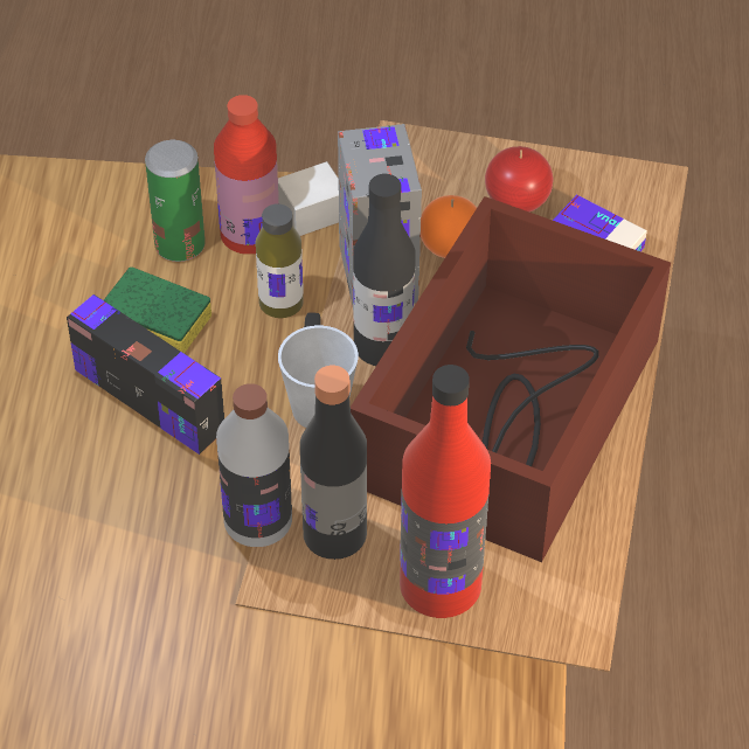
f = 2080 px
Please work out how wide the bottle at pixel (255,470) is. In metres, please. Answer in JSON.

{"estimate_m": 0.06}

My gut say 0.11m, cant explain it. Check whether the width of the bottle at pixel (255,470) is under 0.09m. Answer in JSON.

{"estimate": true}

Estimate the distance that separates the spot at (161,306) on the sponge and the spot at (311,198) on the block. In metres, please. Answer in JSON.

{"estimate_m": 0.2}

